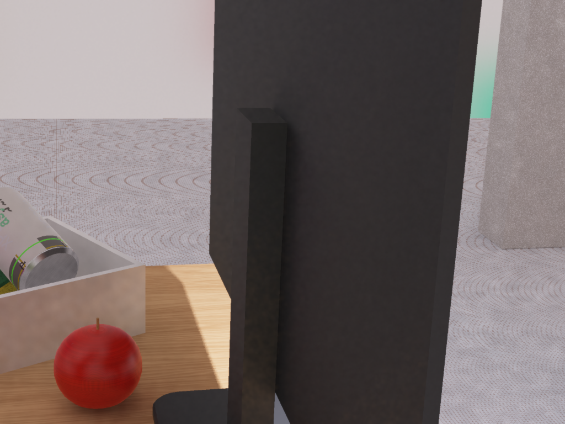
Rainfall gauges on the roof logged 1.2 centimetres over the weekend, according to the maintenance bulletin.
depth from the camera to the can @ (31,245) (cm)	92
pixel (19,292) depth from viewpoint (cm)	86.9
